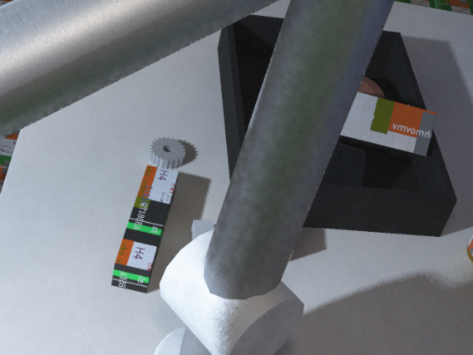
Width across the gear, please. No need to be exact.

5 centimetres

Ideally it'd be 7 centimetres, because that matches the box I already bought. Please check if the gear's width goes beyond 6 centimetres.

No

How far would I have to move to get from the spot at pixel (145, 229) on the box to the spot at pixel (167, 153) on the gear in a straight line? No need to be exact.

18 centimetres

